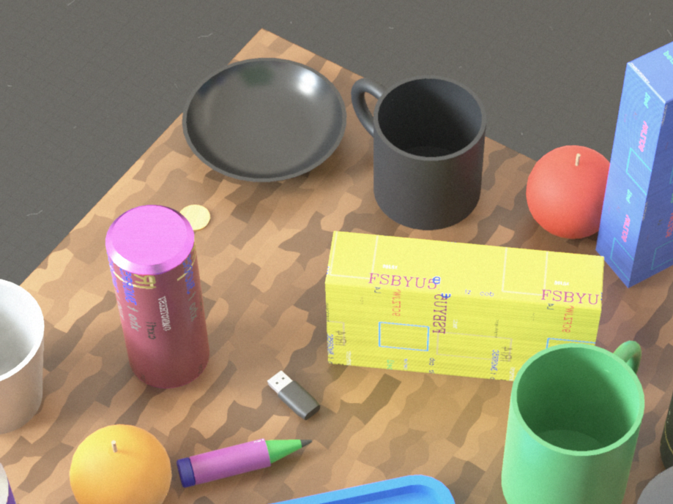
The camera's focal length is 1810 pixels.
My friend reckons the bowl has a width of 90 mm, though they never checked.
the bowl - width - 116 mm
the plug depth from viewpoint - 1176 mm
